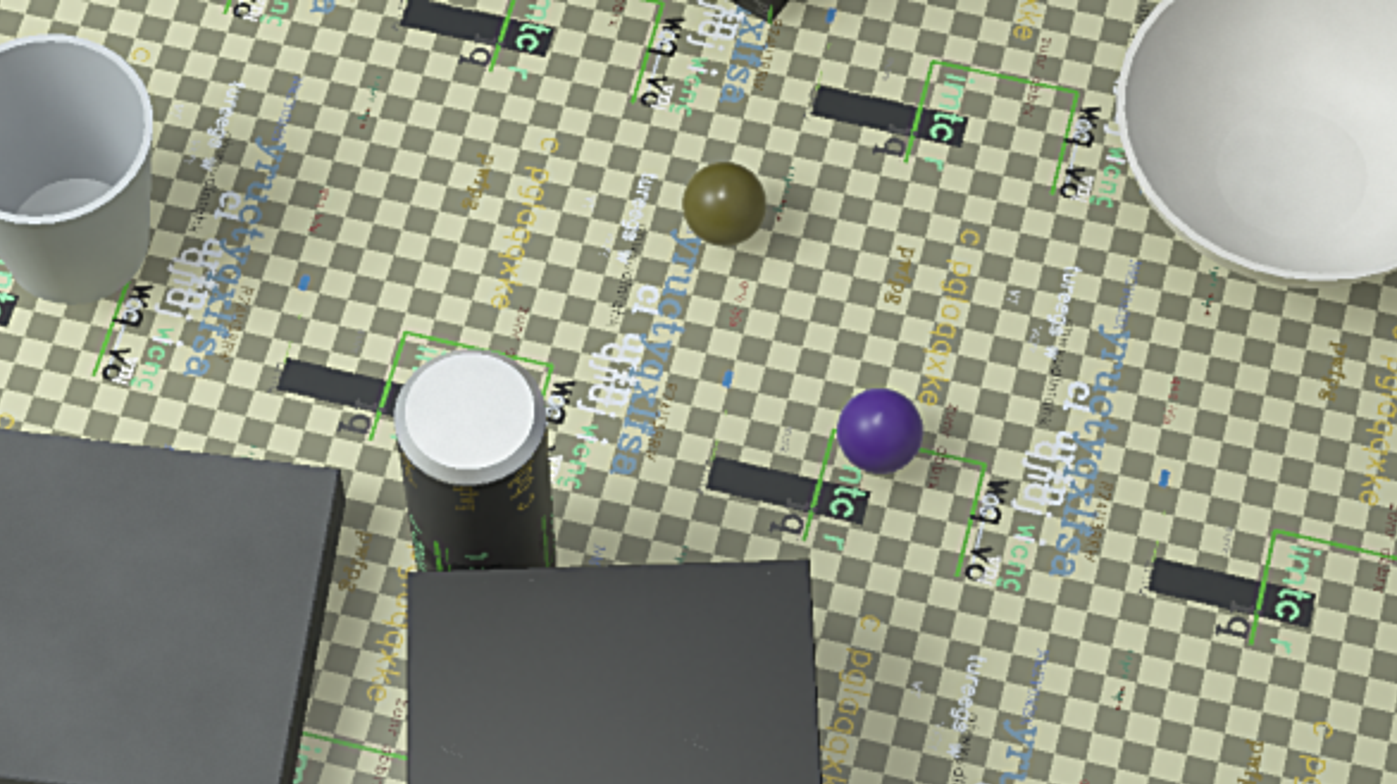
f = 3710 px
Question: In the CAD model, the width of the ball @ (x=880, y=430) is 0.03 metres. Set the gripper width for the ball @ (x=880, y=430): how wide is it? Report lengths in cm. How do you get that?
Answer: Actual span = 3.0 cm (as stated)
There's nothing to calculate: the width is 3.0 cm.
